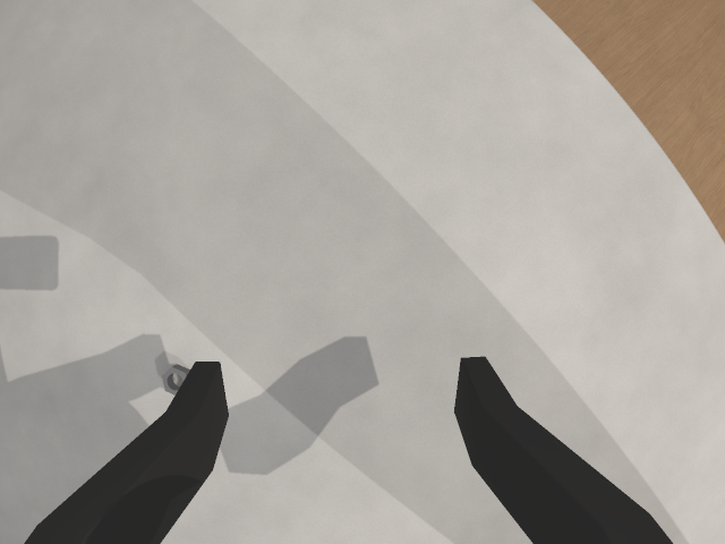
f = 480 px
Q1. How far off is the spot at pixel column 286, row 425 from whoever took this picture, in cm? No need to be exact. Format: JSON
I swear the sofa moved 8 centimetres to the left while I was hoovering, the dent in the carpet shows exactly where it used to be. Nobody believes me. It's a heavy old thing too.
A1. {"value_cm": 22}

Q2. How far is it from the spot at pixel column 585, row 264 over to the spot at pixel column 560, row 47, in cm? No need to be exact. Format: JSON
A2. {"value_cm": 11}

